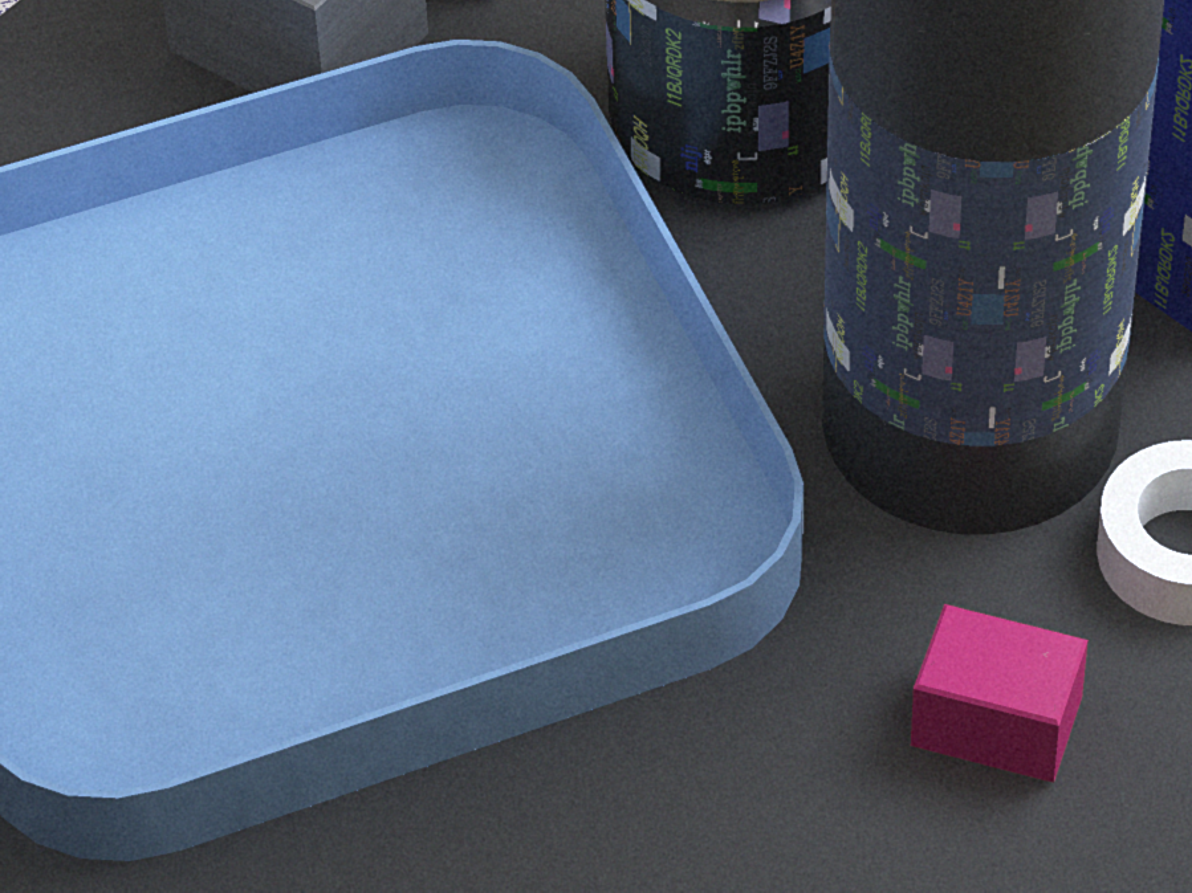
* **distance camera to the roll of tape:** 116.8 centimeters.
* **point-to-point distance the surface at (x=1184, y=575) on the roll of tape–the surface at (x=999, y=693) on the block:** 7.3 centimeters.
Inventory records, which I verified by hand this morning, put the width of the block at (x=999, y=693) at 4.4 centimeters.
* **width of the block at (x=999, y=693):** 4.4 centimeters.
